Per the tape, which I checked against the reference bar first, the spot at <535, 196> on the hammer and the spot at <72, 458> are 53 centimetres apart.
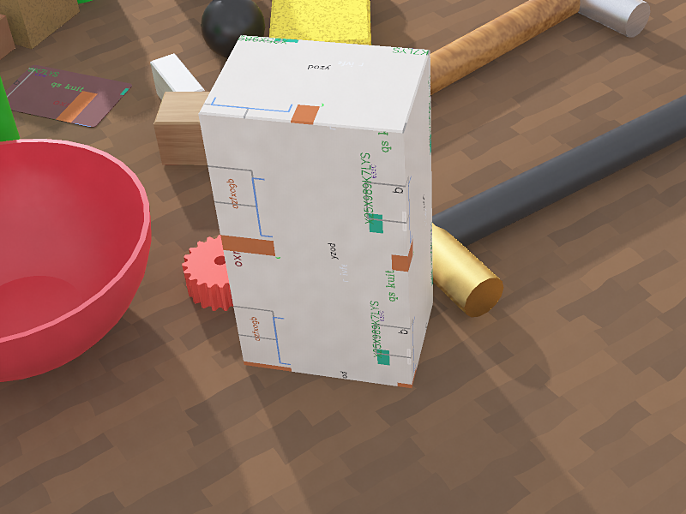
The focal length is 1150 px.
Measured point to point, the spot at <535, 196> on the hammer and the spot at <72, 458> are 53 centimetres apart.
